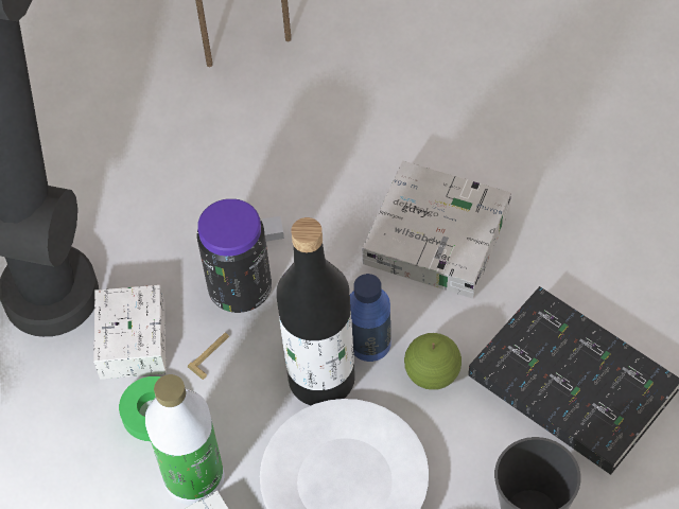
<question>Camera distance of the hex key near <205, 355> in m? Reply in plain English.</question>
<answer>The distance from the camera to the hex key near <205, 355> is 1.76 m.</answer>
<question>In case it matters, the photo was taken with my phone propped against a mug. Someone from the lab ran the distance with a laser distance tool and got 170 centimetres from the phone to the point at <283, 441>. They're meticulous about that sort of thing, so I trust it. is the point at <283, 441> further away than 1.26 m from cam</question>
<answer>yes</answer>
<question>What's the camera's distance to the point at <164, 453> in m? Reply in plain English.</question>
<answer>The distance between the lens and the point at <164, 453> is 1.58 m.</answer>
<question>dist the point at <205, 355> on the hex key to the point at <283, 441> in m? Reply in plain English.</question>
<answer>A straight line from the point at <205, 355> on the hex key to the point at <283, 441> would be 0.15 m long.</answer>
